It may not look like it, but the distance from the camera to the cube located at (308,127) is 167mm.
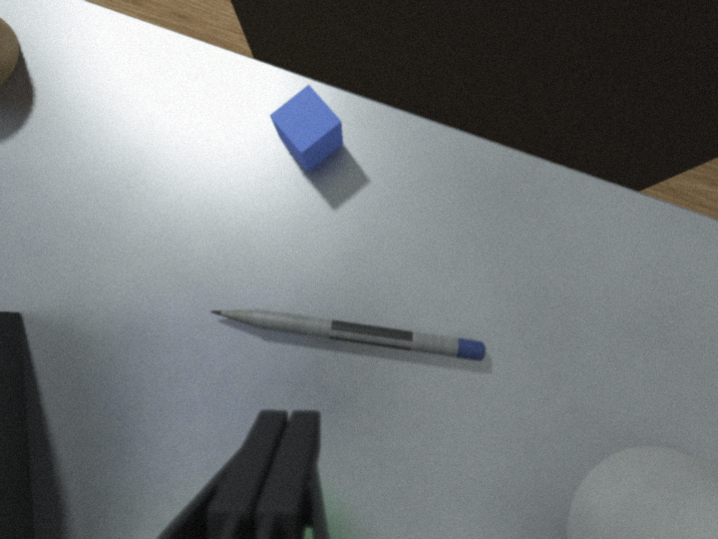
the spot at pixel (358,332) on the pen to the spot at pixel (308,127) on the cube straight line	93mm
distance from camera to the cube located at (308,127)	167mm
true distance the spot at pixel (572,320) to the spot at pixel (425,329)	70mm
